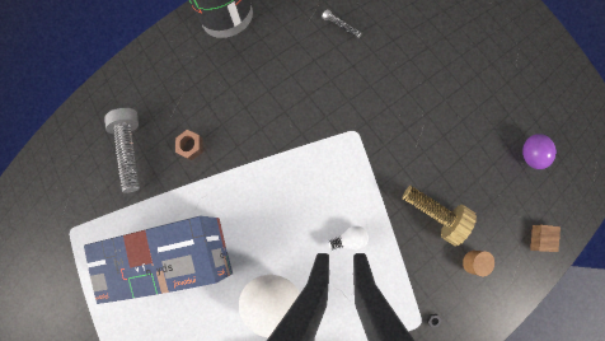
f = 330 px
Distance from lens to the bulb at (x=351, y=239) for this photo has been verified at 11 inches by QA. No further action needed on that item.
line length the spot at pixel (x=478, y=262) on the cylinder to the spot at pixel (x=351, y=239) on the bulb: 4.9 inches.
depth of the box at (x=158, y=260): 9.7 inches.
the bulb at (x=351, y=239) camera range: 11 inches.
